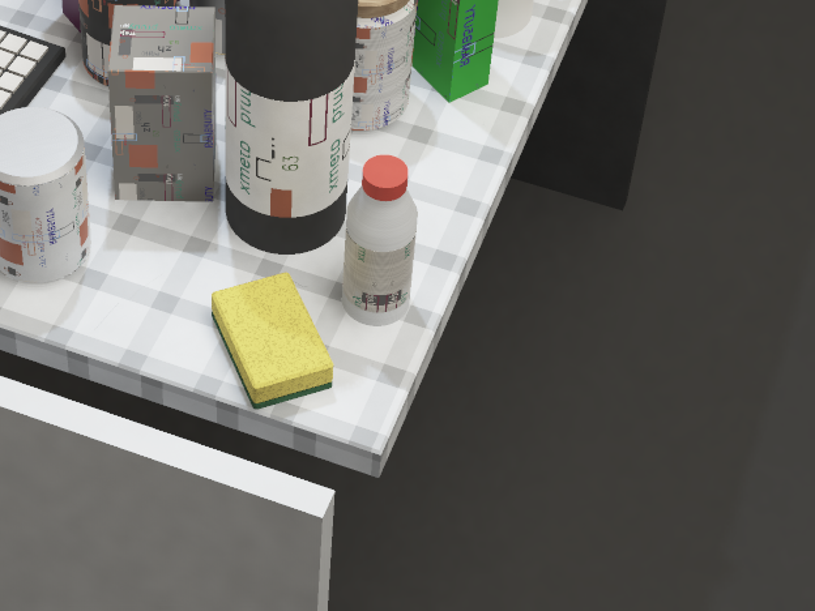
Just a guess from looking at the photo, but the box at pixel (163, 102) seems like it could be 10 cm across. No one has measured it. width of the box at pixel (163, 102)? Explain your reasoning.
Distance: about 146.5 cm
Endpoints: (110, 103), (214, 103)
Apparent size = 214 - 110 = 104 px
Focal length: about 2100 px
Real size = distance * apparent size / focal length = 146.5 * 104 / 2100 = 7.3 cm
